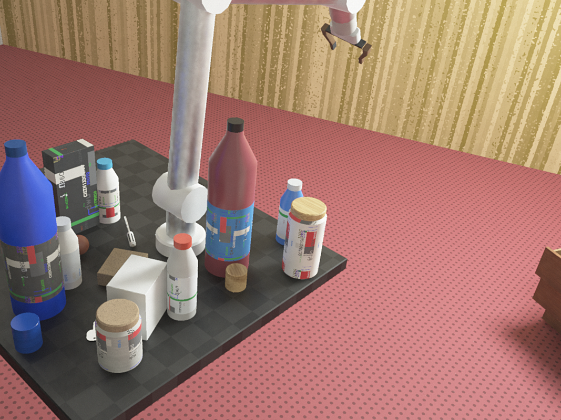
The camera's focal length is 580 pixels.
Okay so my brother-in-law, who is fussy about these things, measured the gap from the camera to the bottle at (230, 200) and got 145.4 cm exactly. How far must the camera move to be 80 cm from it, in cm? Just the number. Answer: 65.4
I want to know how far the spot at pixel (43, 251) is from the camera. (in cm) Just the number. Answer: 129
